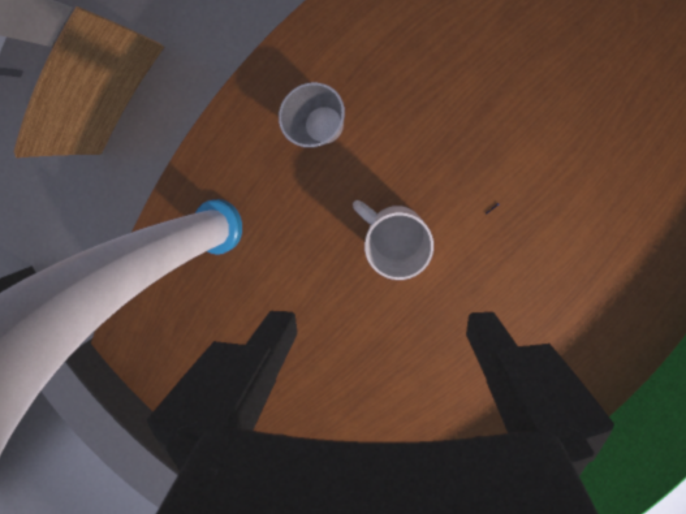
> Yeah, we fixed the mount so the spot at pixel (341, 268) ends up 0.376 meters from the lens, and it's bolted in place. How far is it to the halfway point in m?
0.188
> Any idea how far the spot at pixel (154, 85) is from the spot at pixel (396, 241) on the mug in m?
1.229
